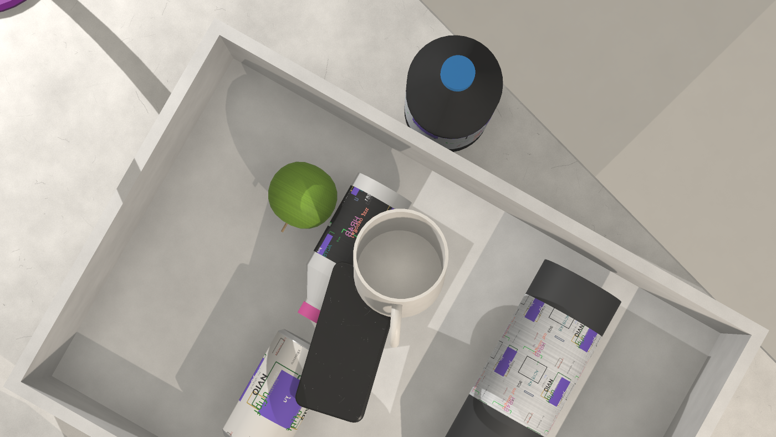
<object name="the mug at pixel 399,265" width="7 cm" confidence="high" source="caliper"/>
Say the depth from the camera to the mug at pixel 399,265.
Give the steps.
True size = 7.0 cm (as stated)
Edge pixels: (356, 238), (433, 301)
Size in pixels = √((433 − 356)² + (301 − 238)²) = 99 px
Focal length ≈ 1910 px
Depth = focal length × true size ÷ size in pixels = 1910 × 7.0 ÷ 99 = 135.1 cm
